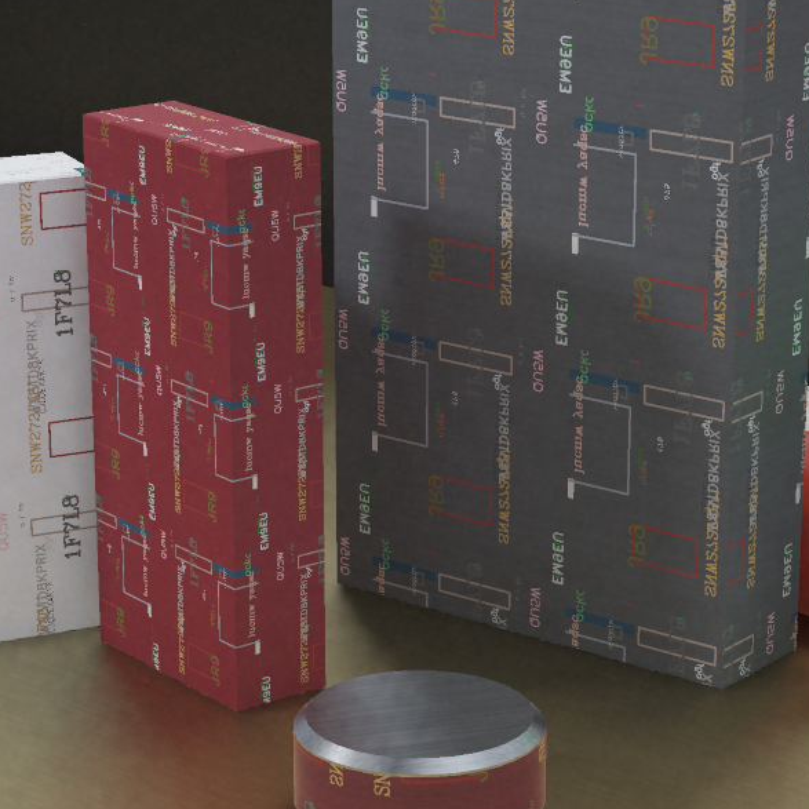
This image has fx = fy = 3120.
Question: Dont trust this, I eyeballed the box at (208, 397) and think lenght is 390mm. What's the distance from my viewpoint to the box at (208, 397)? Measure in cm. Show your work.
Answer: True size: about 21.4 cm
Opposite edges: (201, 109), (207, 694)
Size in pixels = sqrt((207 - 201)^2 + (694 - 109)^2) = 585 px
Depth = focal length * true size / size in pixels = 3120 * 21.4 / 585 = 114.1 cm
